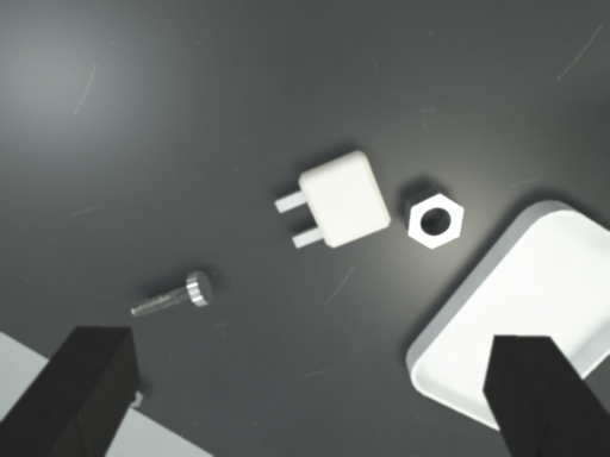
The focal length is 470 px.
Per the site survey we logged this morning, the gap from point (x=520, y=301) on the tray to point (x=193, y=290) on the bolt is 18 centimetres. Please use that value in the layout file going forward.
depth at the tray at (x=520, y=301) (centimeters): 26
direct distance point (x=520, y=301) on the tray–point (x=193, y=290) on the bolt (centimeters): 18
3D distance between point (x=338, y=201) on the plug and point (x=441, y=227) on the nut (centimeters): 6
